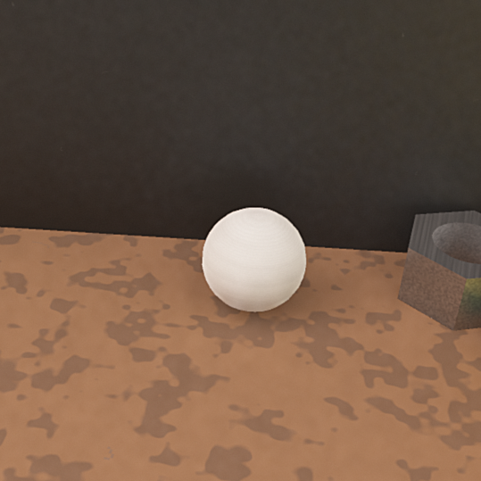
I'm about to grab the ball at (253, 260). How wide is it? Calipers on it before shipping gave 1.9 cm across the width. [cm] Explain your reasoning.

Real size = 1.9 cm (given)
There's nothing to calculate: the width is 1.9 cm.
